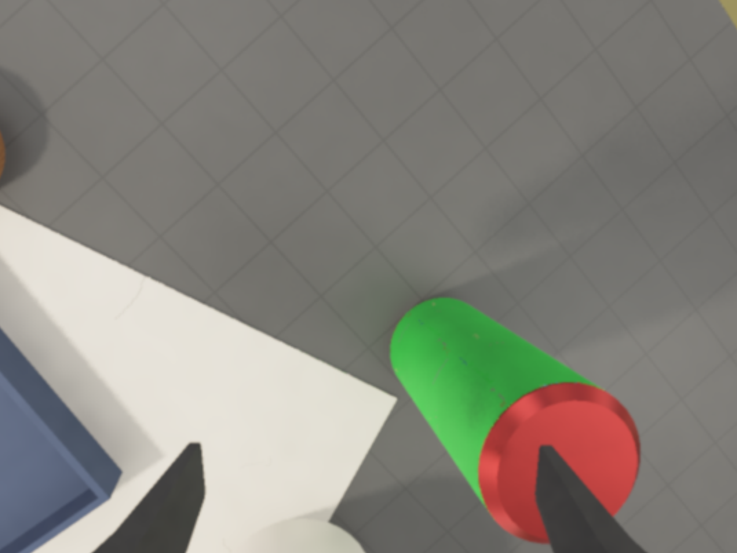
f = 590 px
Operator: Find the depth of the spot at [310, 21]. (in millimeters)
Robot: 274 millimetres
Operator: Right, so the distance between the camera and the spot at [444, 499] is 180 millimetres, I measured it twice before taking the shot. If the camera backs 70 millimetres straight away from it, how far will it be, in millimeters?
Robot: 250 millimetres
